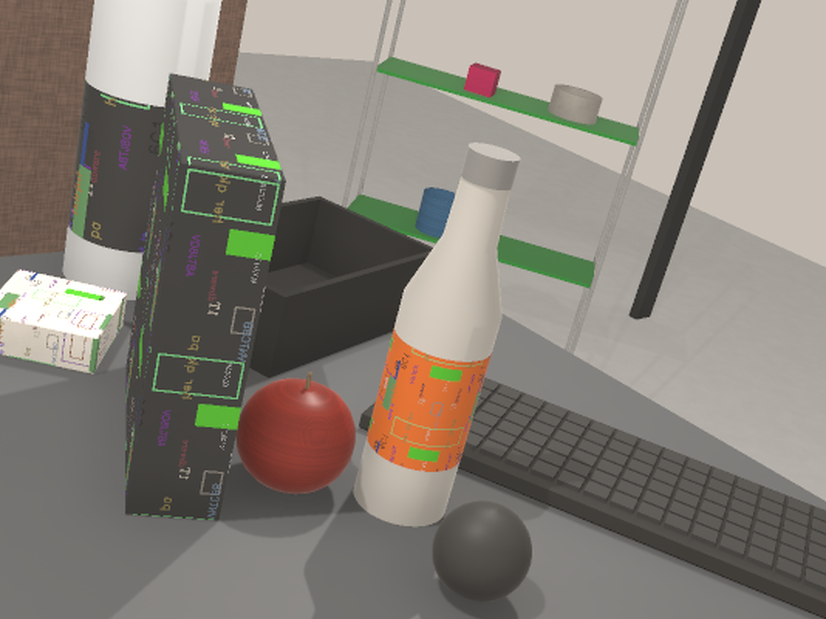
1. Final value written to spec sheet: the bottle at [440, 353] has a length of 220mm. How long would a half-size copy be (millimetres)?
110mm
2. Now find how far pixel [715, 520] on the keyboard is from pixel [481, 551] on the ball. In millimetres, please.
210mm
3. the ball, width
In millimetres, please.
51mm
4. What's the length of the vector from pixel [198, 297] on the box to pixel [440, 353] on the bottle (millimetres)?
132mm
